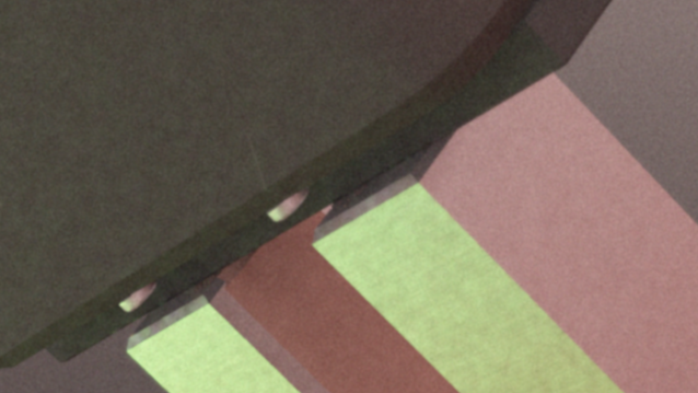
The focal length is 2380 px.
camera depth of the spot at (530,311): 25 cm
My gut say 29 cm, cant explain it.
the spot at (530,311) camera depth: 25 cm
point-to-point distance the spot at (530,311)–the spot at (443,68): 4 cm
